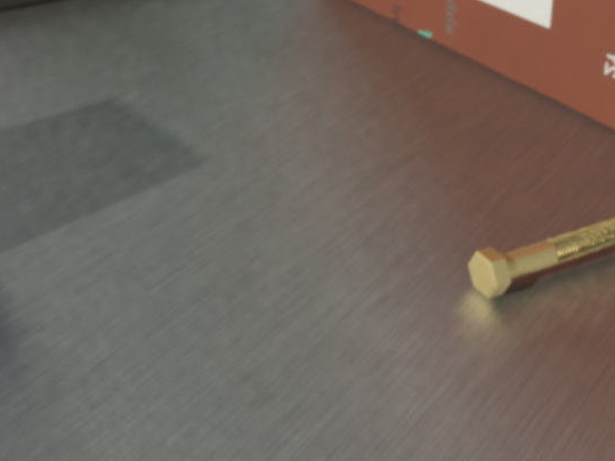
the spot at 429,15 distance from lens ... 29.8 cm.
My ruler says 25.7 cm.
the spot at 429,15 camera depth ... 25.7 cm.
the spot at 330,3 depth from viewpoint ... 28.8 cm.
